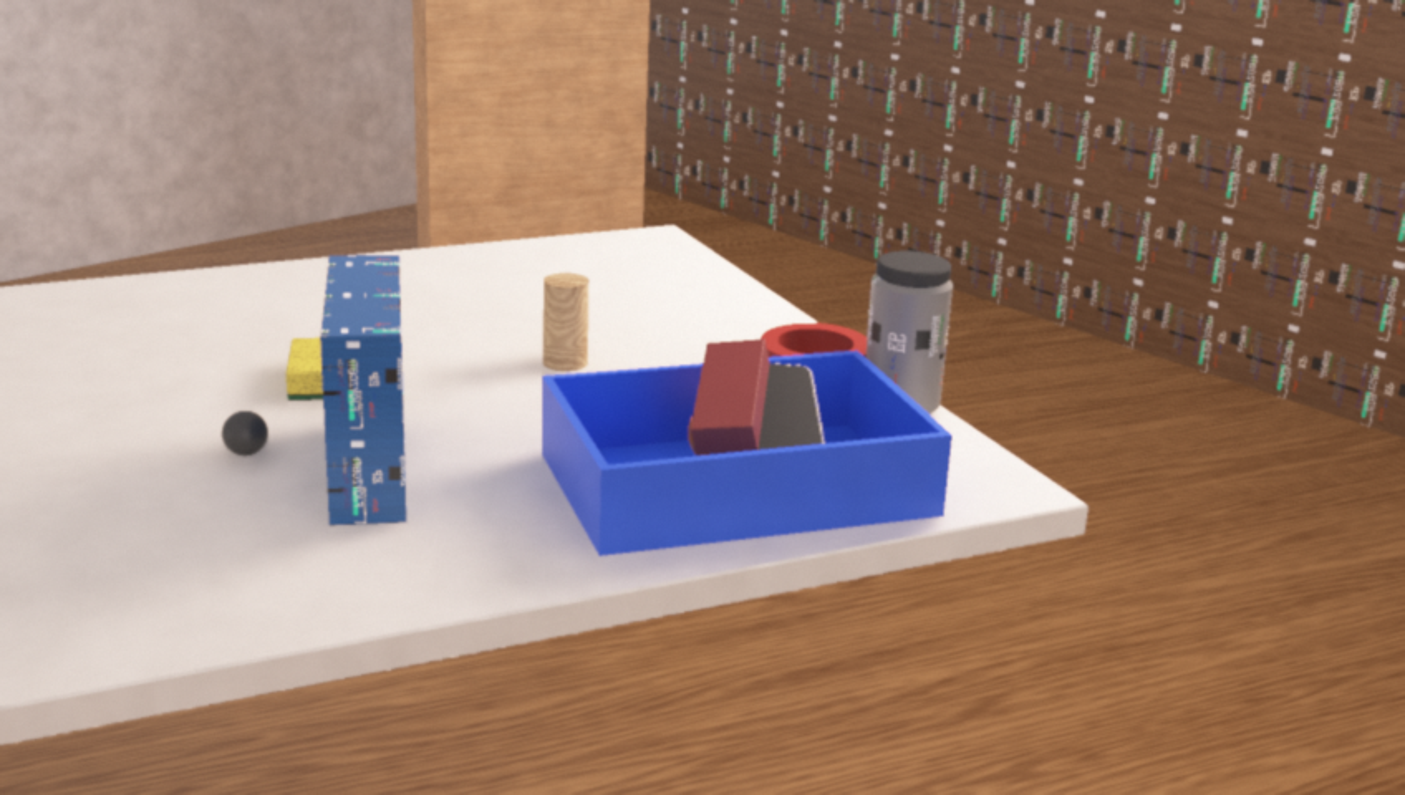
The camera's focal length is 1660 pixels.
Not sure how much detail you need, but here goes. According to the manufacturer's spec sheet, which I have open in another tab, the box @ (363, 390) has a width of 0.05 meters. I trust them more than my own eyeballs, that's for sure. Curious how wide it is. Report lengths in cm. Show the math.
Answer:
Actual size ≈ 5.0 cm, as given
No estimate is needed, so the answer is 5.0 cm.
